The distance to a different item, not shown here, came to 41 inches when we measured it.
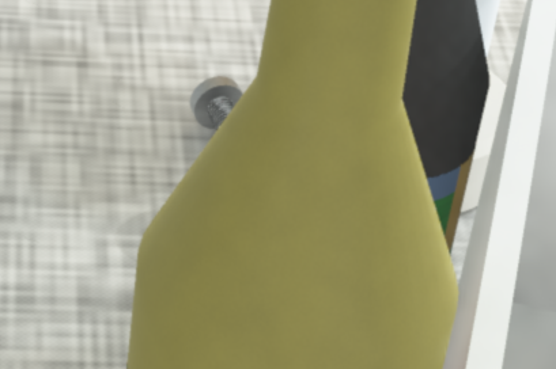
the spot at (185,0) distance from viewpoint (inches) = 35
